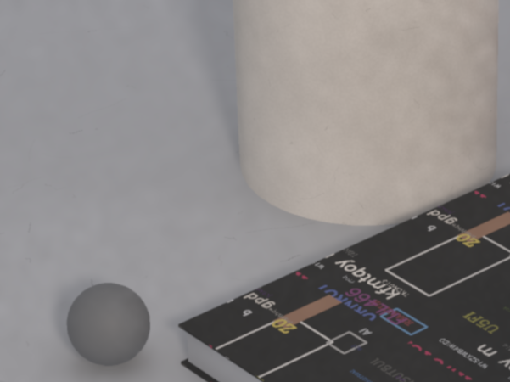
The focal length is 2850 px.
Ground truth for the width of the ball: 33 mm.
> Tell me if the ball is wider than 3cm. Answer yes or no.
Yes
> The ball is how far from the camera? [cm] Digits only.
114.6
